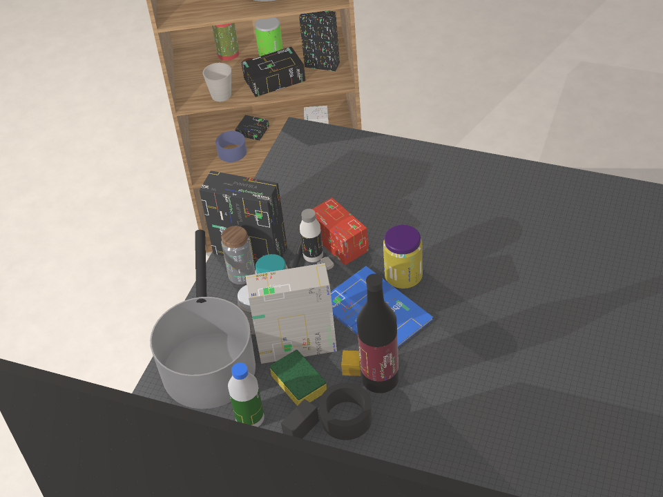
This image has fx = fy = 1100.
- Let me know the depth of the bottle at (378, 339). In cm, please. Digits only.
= 207
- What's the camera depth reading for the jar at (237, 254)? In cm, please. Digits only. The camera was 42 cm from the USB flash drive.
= 234
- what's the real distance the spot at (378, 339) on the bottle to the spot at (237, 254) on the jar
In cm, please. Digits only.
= 43
